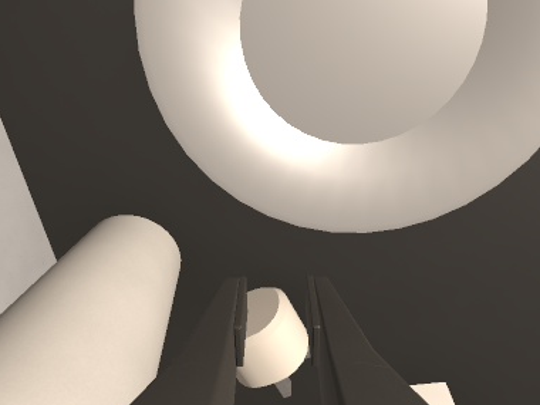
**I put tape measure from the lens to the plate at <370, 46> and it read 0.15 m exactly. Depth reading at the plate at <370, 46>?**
According to the information above, 0.15 m.

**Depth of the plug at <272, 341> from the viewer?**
That's 0.178 m.

